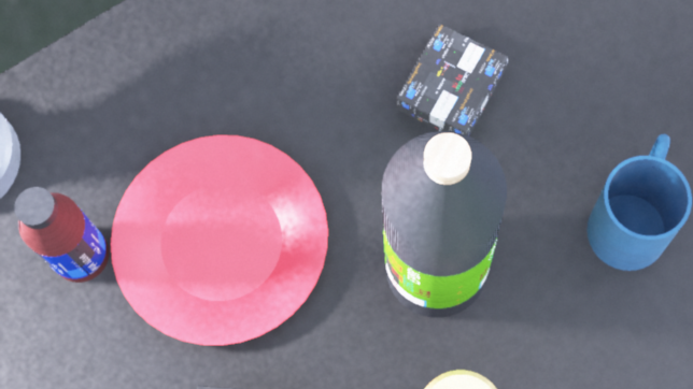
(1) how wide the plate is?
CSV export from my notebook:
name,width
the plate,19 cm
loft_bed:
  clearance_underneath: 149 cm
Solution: 19 cm
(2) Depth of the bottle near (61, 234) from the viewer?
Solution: roughly 106 cm
